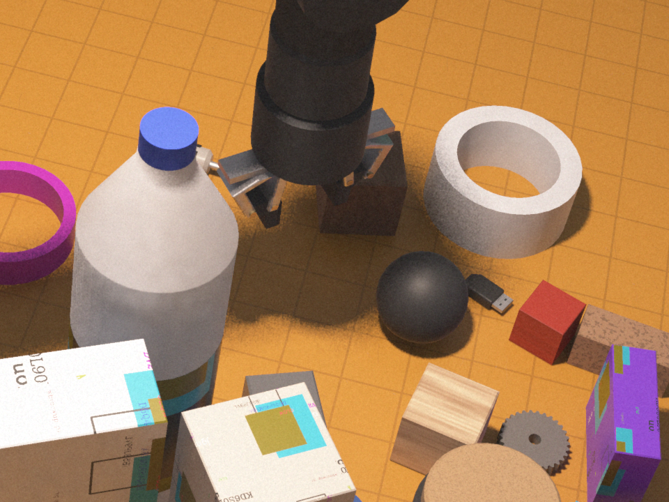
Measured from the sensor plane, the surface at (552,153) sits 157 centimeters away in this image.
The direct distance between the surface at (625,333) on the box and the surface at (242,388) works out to 30 centimeters.
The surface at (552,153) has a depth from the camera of 157 centimeters.
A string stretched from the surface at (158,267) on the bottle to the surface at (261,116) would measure 19 centimeters.
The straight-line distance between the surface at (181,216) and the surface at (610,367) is 42 centimeters.
